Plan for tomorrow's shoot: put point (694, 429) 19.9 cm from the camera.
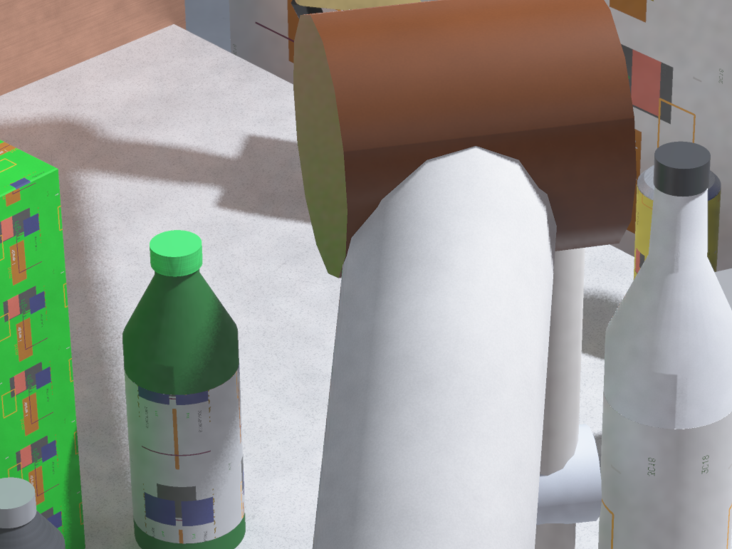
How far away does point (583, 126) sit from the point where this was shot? 121 cm
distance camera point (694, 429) 174.1 cm
